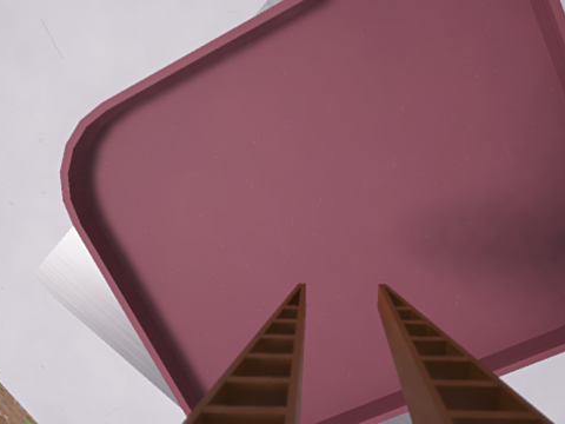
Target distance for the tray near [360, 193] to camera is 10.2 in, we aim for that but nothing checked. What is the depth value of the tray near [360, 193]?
10 in
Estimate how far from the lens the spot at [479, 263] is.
10 in
